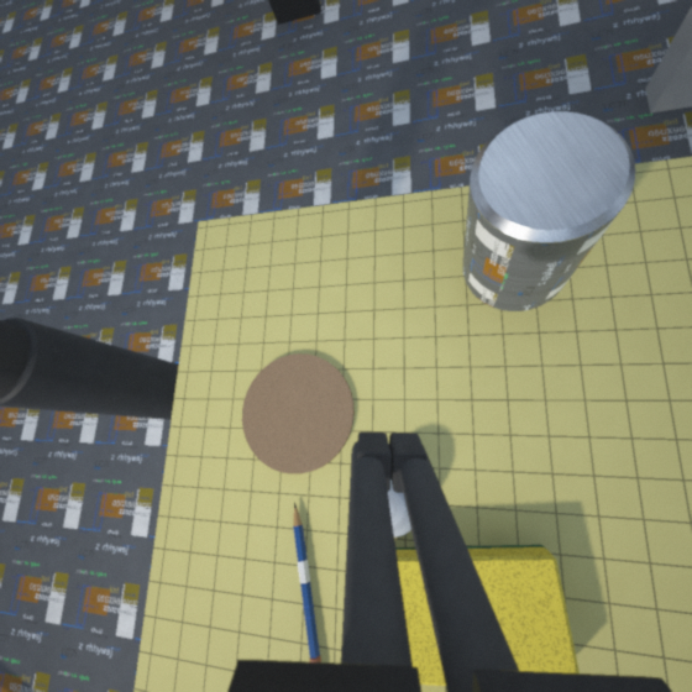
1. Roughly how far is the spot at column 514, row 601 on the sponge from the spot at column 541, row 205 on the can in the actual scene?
I'd say 21.5 cm.
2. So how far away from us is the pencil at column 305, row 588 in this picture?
The depth is 26.2 cm.
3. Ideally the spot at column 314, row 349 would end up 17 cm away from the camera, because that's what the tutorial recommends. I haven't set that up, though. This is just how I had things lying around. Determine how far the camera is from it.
I'd estimate 31.2 cm.
